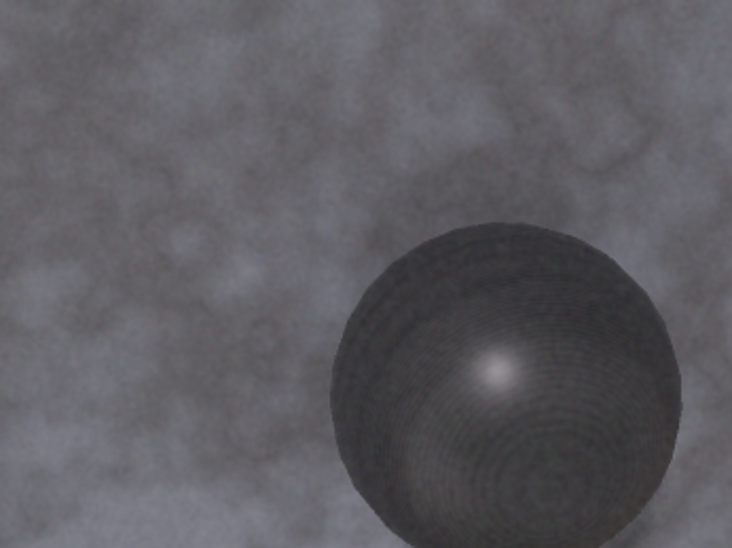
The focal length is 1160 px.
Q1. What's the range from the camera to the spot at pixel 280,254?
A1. 5.7 in.

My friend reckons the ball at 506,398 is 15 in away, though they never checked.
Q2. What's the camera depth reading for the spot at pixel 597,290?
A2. 4.7 in.

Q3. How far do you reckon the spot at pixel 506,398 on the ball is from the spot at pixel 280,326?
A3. 1.7 in.

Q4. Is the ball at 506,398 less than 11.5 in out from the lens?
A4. Yes.

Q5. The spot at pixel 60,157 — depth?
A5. 5.3 in.

